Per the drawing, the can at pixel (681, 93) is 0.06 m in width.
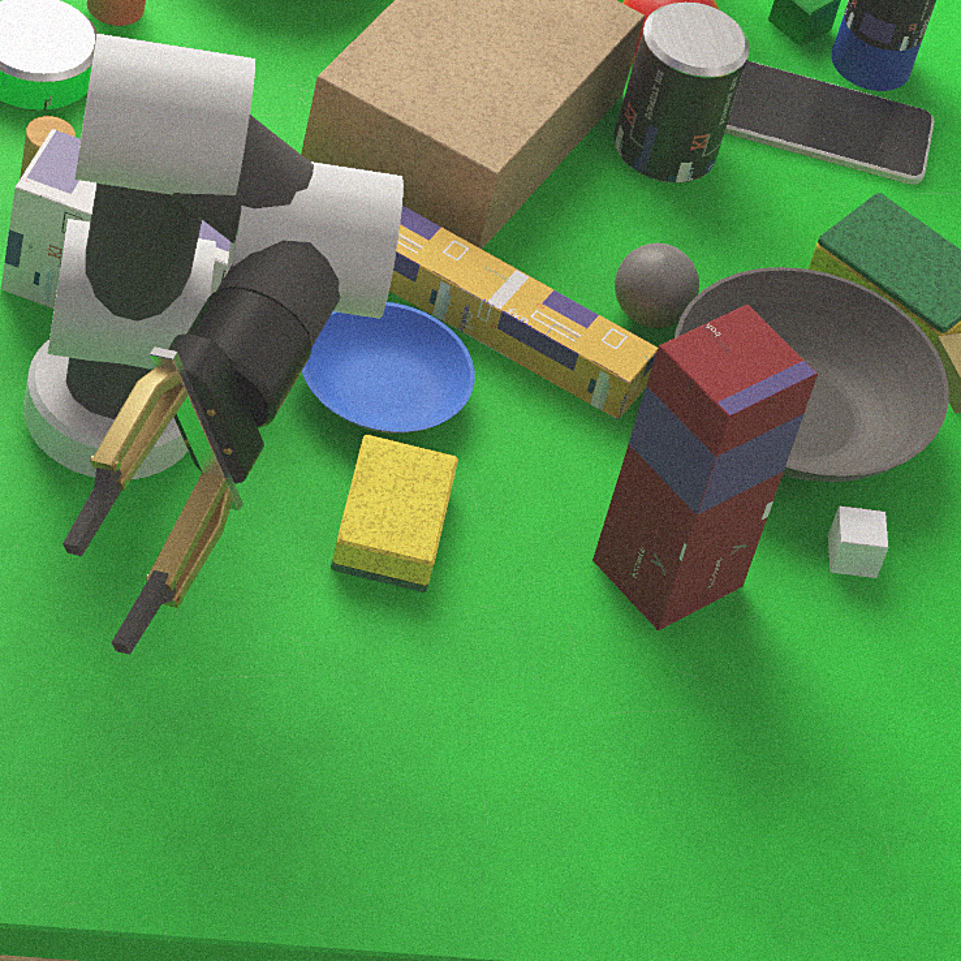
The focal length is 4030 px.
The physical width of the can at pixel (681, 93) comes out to 0.06 m.
